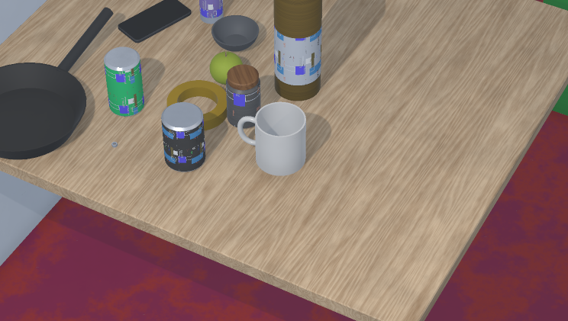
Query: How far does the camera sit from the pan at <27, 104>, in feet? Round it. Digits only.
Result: 9
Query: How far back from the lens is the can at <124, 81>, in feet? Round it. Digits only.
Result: 9
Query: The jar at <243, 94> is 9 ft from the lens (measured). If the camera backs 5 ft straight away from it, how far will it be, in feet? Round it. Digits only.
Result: 14
